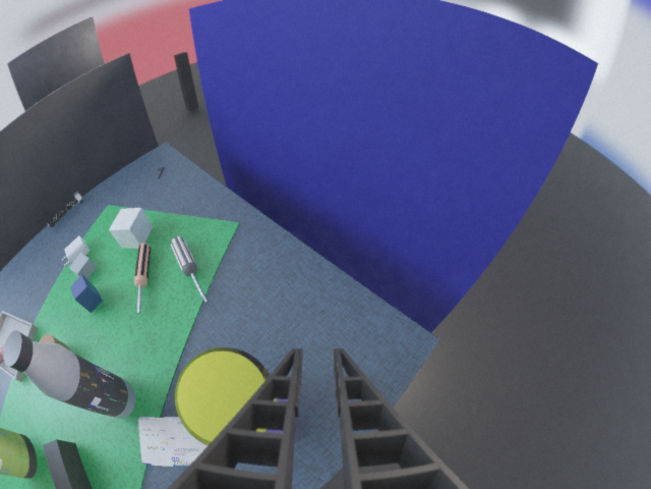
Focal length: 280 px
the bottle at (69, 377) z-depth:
136 mm
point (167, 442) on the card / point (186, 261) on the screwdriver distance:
217 mm
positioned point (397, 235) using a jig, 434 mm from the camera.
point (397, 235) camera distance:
434 mm
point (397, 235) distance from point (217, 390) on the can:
360 mm
